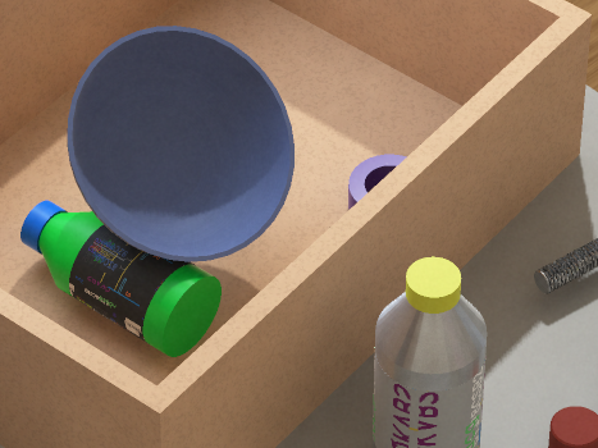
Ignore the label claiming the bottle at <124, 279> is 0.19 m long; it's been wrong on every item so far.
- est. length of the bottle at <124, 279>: 0.13 m.
